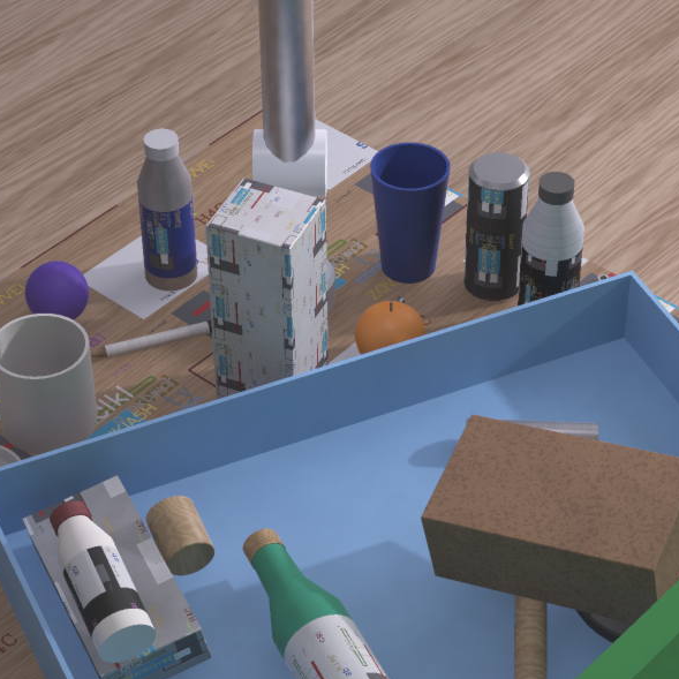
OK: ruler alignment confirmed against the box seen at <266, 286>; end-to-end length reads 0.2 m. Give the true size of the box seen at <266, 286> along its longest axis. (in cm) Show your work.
Physical span ≈ 20.0 cm (given)
There's nothing to calculate: the length is 20.0 cm.
